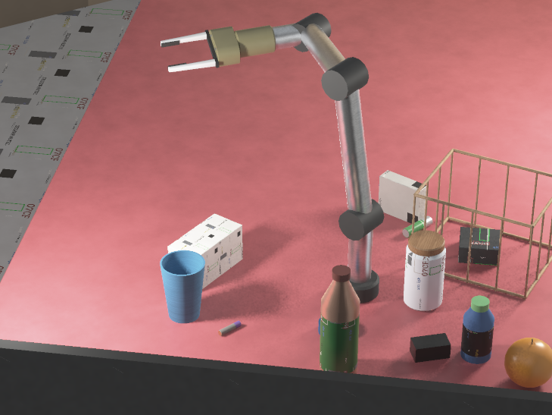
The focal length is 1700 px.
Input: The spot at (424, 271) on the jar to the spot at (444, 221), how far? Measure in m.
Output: 0.3 m or so.
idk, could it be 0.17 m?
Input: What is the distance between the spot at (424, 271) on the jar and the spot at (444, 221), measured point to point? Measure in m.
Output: Looks like 0.3 m.
